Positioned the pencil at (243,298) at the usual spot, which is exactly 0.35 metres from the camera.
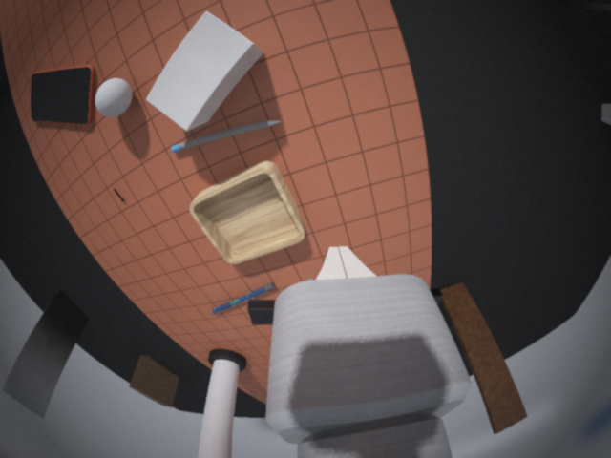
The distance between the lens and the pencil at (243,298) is 0.35 metres.
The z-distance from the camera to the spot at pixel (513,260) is 1.41 metres.
